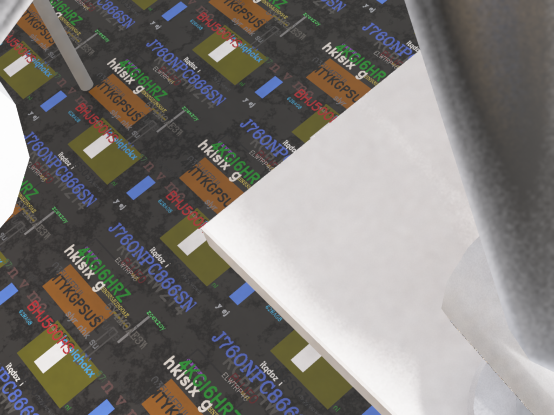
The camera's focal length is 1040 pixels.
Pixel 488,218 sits 0.359 m from the camera.
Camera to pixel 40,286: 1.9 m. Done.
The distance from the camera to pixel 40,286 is 1.9 m.
